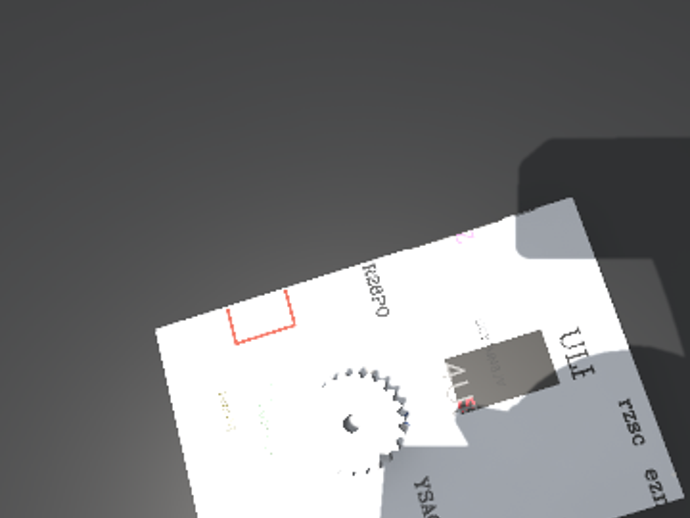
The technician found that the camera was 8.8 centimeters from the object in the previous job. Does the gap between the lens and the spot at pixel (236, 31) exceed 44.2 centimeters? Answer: No.
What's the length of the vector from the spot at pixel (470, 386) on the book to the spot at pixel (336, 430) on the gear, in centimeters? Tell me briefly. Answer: ~6 centimeters
